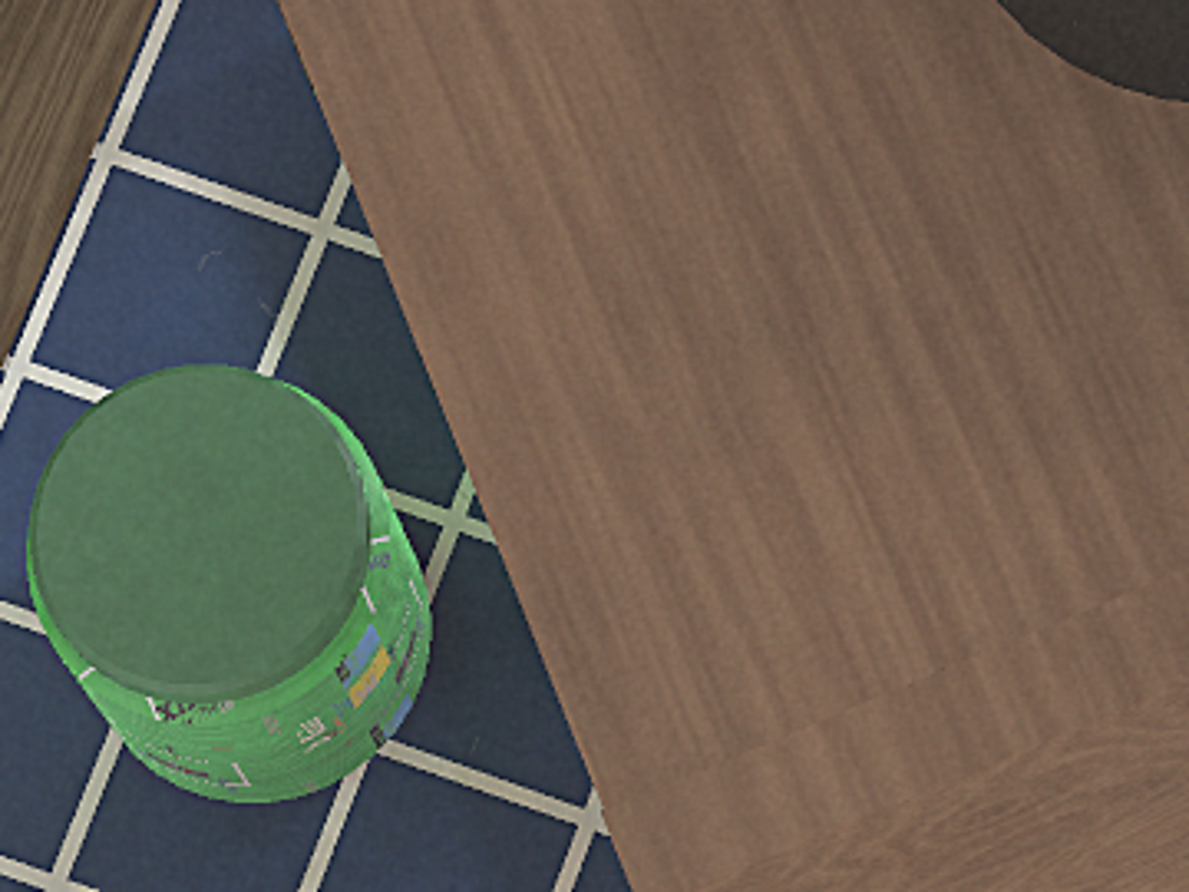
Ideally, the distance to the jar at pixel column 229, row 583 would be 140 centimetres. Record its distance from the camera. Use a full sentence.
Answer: The jar at pixel column 229, row 583 is at a depth of 156 centimetres.
